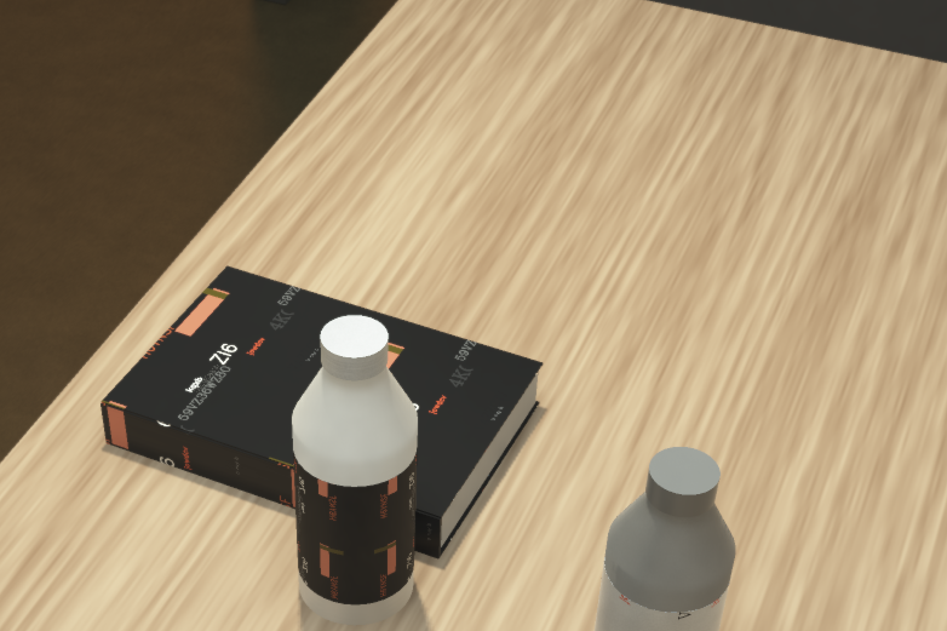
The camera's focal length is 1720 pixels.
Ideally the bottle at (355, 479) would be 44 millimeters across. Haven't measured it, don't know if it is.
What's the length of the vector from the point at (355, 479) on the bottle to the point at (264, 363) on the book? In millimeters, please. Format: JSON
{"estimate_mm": 188}

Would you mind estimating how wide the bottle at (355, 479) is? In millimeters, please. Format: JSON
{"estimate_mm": 56}

